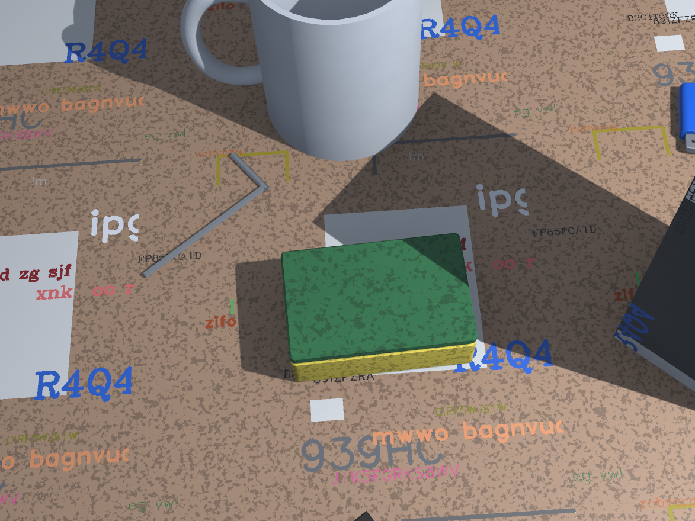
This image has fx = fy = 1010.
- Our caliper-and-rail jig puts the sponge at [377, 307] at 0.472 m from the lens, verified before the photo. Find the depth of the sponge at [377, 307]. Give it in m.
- Along the camera's viewing axis, the sponge at [377, 307] is 0.472 m out.
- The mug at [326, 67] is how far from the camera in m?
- The z-distance from the camera to the mug at [326, 67] is 0.475 m.
